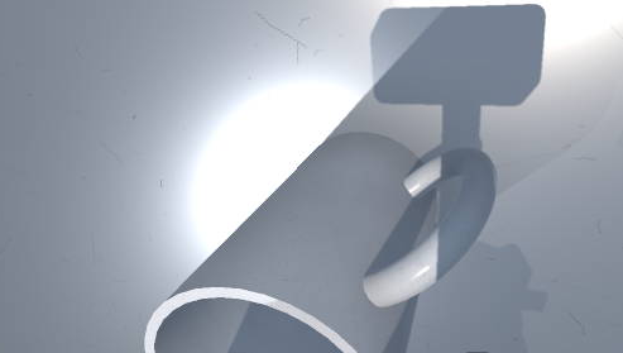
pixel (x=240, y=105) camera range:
21 cm
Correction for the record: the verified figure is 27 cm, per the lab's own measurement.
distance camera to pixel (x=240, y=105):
27 cm
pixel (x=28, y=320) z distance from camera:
46 cm
